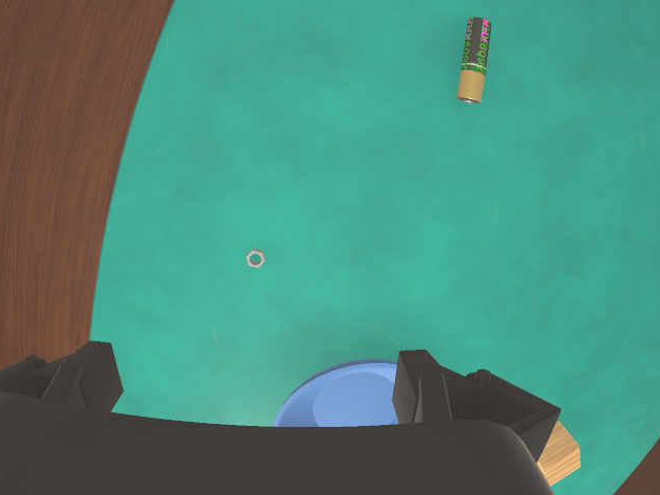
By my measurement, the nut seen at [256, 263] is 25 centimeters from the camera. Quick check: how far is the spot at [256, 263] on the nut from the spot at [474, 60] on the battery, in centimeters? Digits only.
19.2
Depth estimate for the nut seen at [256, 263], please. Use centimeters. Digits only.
25
